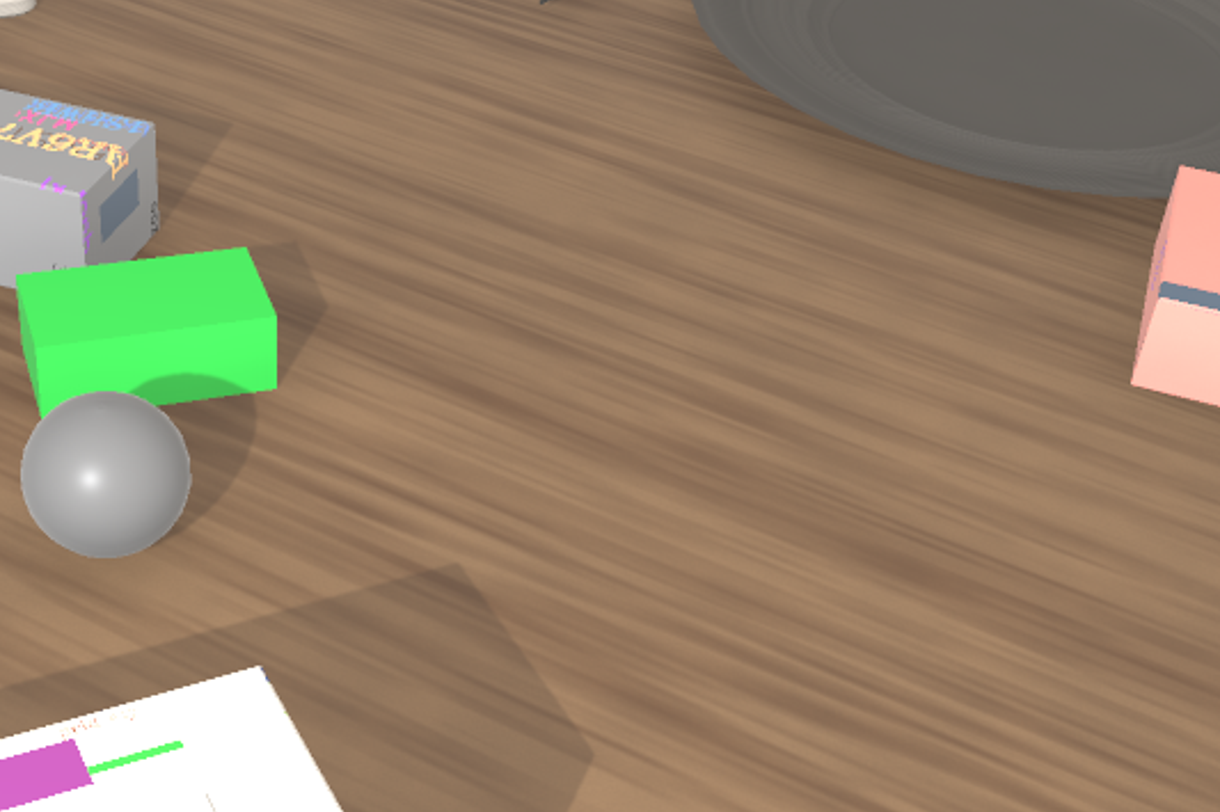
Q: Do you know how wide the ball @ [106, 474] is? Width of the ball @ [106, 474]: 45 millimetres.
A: 45 millimetres wide.
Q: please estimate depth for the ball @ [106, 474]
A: 528 millimetres.
